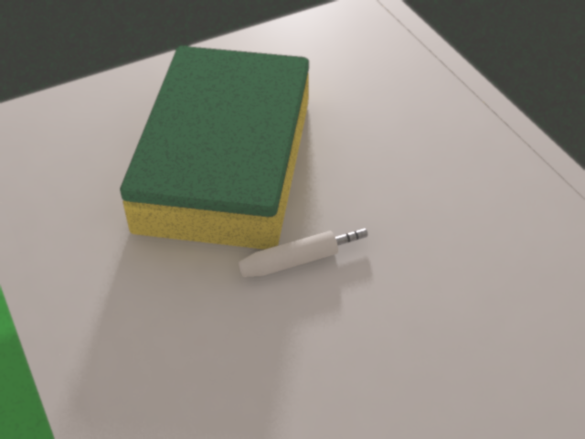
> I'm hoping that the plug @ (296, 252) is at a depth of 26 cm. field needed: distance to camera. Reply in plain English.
Roughly 30.5 cm.
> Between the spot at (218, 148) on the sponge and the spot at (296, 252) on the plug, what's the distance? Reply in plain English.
About 5.2 cm, straight-line.
